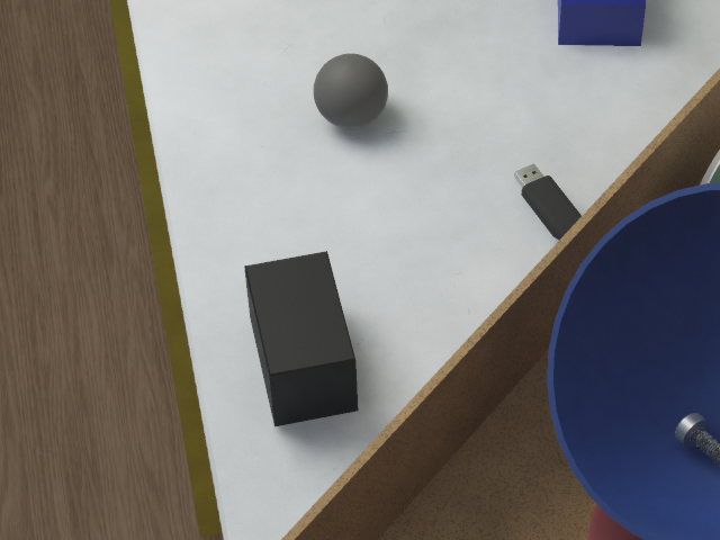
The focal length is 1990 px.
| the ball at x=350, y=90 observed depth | 1037 millimeters |
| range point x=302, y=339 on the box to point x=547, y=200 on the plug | 168 millimeters |
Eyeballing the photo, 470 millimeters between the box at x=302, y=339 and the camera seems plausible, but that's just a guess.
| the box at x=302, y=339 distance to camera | 928 millimeters |
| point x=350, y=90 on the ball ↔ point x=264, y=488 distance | 227 millimeters |
